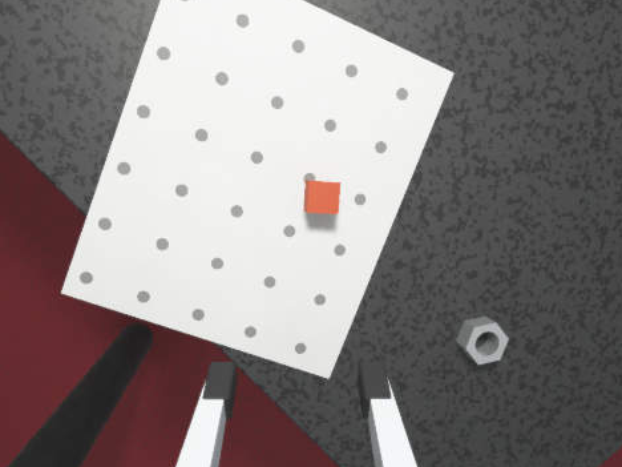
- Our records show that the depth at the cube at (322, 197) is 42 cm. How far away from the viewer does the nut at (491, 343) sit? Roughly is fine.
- 49 cm.
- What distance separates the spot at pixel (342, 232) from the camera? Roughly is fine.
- 46 cm.
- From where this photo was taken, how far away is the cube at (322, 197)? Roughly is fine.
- 42 cm.
